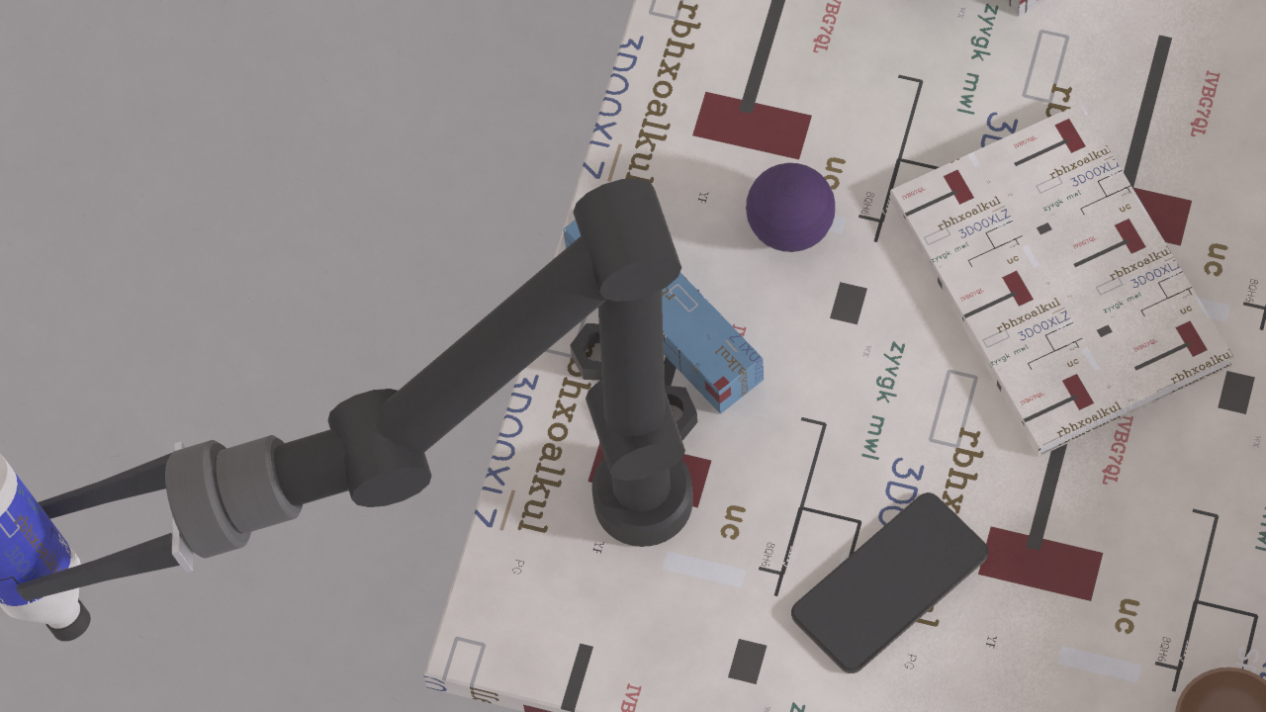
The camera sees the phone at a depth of 350 cm.
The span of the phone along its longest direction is 15 cm.
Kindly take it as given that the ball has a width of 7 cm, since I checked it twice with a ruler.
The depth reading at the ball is 367 cm.
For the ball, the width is 7 cm.
